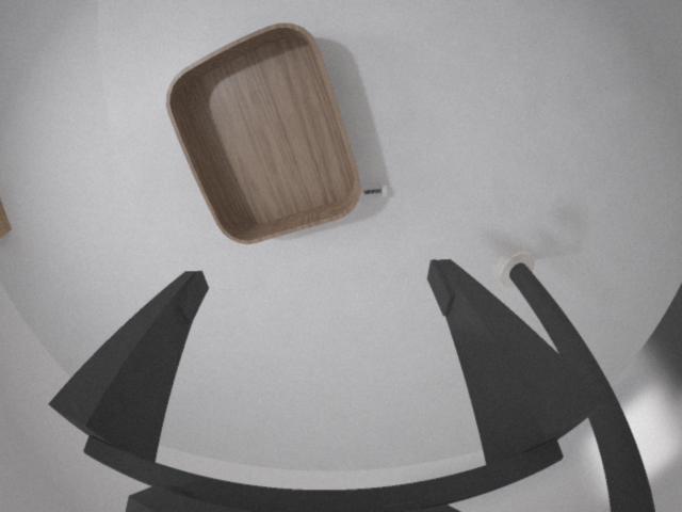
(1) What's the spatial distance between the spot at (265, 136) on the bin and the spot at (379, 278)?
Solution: Roughly 981 mm.
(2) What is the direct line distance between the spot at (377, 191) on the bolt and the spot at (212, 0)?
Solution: Somewhere around 398 mm.
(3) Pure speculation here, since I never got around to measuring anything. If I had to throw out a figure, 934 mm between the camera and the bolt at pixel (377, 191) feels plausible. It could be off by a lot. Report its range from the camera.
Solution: Maybe 385 mm.
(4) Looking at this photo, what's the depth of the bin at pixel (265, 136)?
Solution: I'd say 349 mm.
